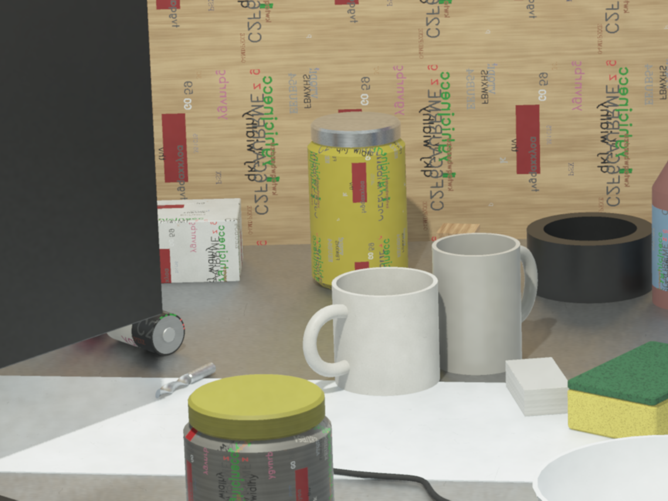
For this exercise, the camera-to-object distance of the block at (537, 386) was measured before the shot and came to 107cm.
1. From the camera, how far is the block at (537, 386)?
107cm
